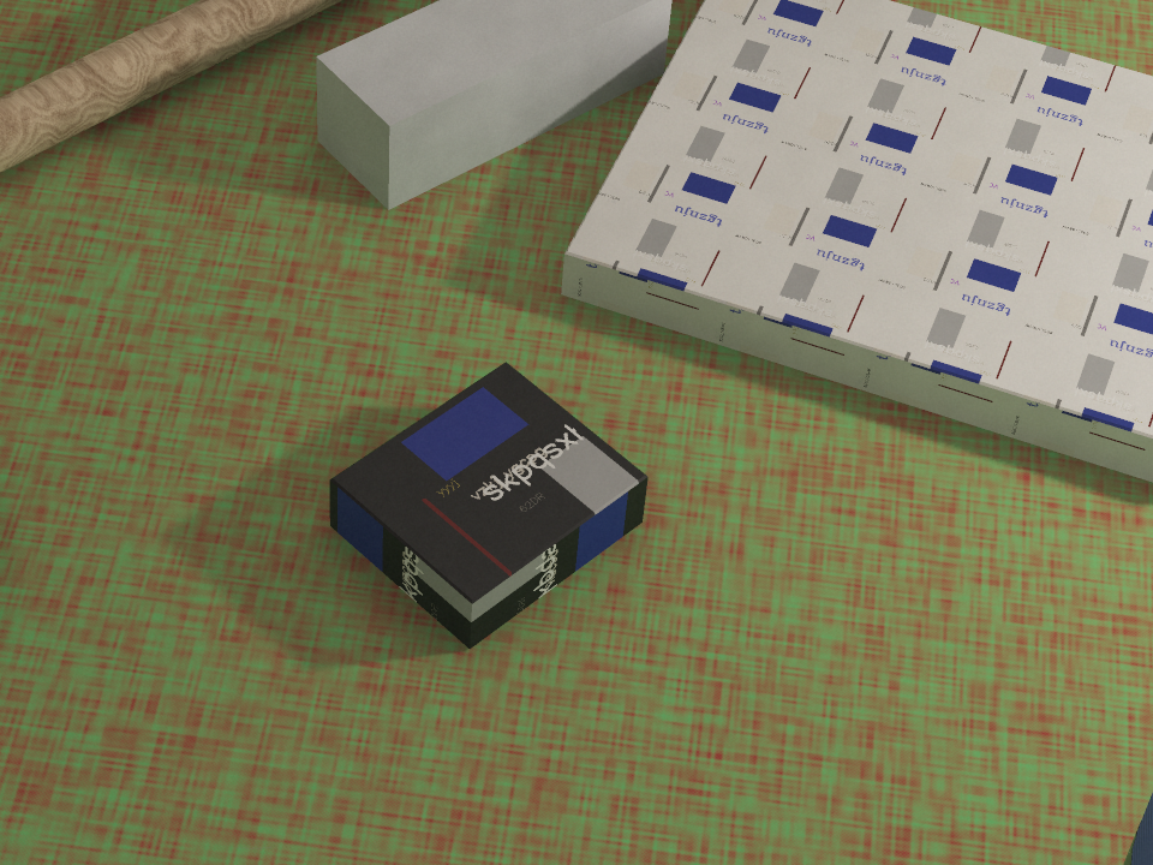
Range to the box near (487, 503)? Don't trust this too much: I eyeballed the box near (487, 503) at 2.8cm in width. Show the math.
True span ≈ 8.5 cm
Endpoints: (386, 574), (586, 427)
Span in pixels = √((586 − 386)² + (574 − 427)²) = 248 px
Focal length ≈ 2690 px
Depth = focal length × true span ÷ span in pixels = 2690 × 8.5 ÷ 248 = 92.2 cm
